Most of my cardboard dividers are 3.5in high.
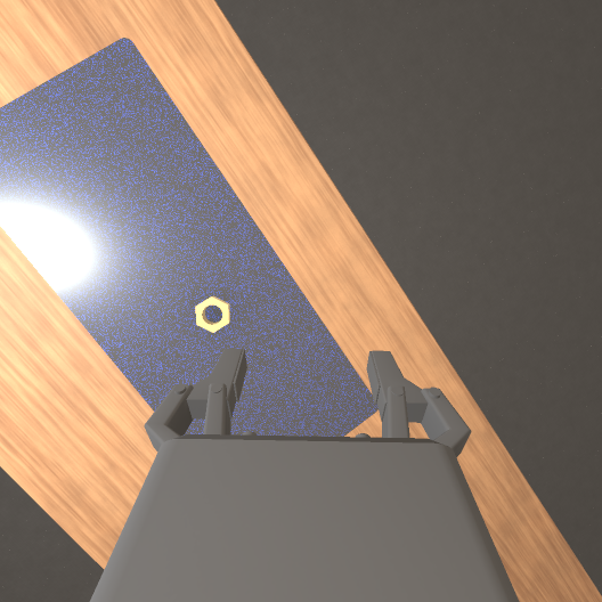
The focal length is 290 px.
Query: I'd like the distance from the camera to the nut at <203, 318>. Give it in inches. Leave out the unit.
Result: 14.2
